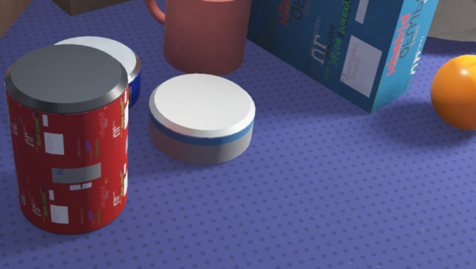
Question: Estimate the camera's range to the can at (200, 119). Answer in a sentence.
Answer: The distance between the lens and the can at (200, 119) is 50.9 centimeters.

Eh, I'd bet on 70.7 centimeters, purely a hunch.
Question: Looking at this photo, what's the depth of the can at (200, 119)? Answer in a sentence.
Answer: Seen from the camera, the can at (200, 119) lies at a depth of 50.9 centimeters.

